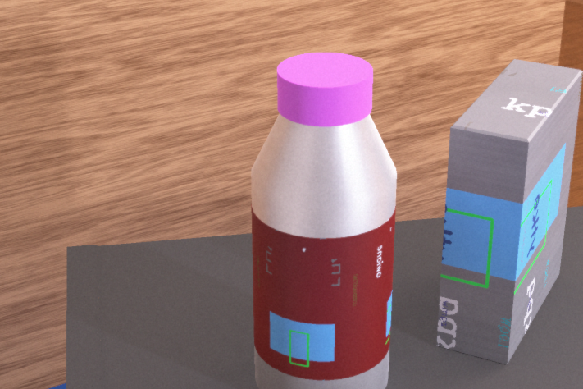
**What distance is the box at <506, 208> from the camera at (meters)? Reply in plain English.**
Close to 0.4 metres.

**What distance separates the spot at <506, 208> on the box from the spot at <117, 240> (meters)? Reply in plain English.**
About 0.5 metres.

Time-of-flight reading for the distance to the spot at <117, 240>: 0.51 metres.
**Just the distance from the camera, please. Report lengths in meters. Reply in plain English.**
Based on your figure, 0.51 metres.

